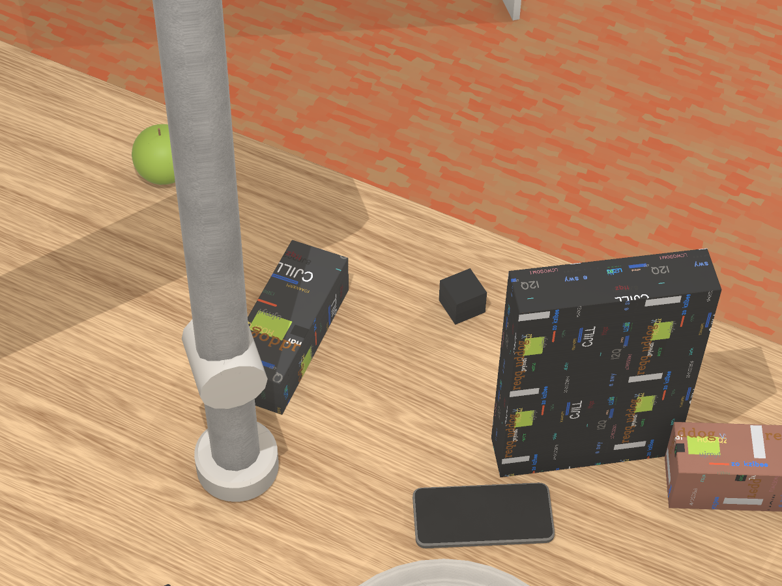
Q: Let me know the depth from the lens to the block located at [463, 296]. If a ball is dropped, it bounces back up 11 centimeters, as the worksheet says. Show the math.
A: Real span ≈ 5.1 cm
Edges: (442, 304), (483, 287)
Span in the image = √((483 − 442)² + (304 − 287)²) = 44 px
Focal length ≈ 1630 px
Depth = focal length × real span ÷ span in the image = 1630 × 5.1 ÷ 44 = 188.9 cm
